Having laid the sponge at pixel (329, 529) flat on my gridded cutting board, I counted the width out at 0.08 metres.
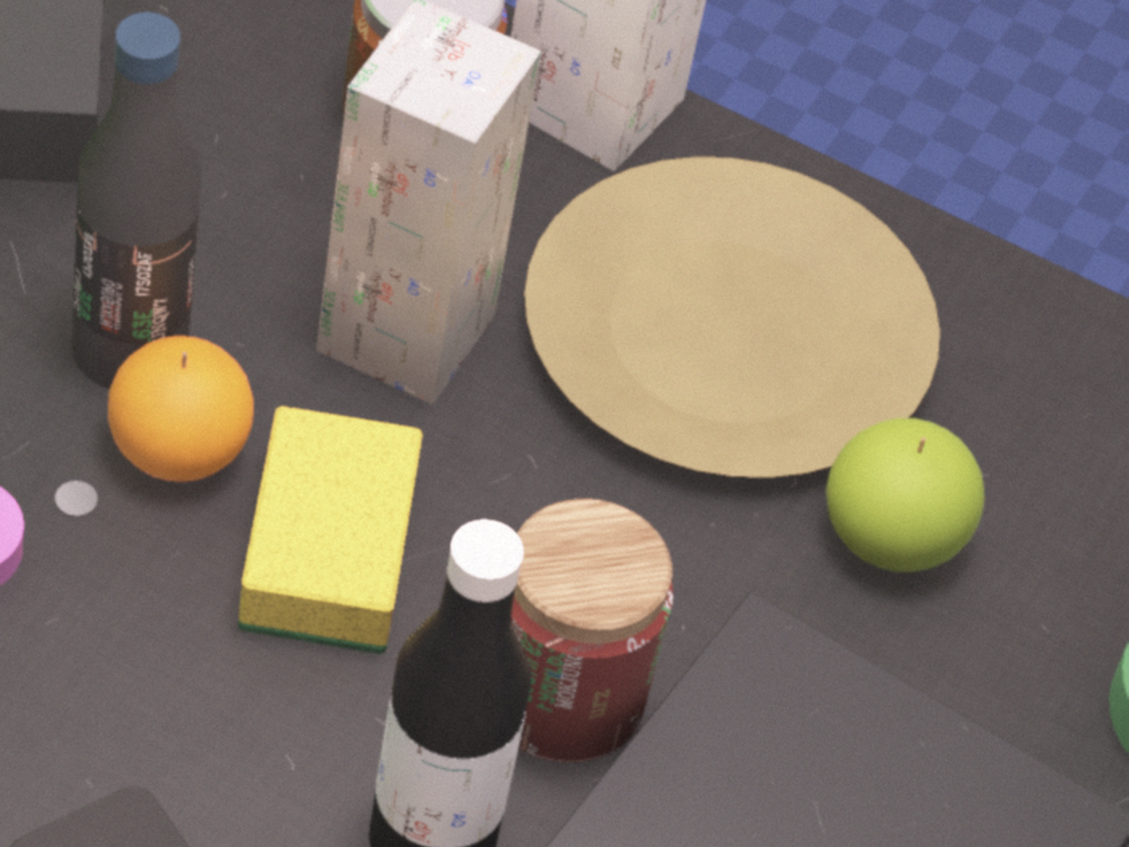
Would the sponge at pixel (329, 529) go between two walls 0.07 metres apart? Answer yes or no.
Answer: No
